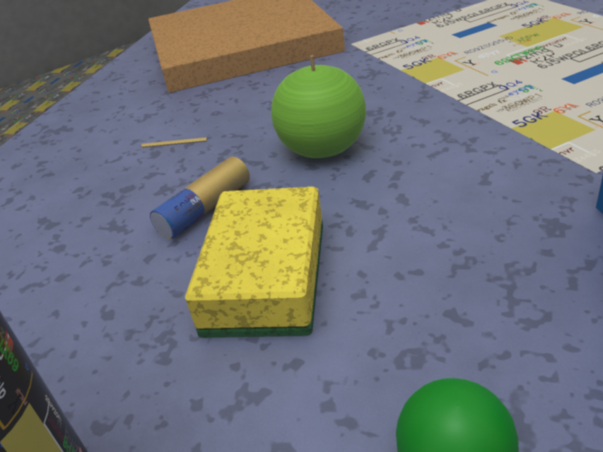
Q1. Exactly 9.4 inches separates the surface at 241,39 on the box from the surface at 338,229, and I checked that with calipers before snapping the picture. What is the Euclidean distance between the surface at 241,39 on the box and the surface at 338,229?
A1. 9.4 inches

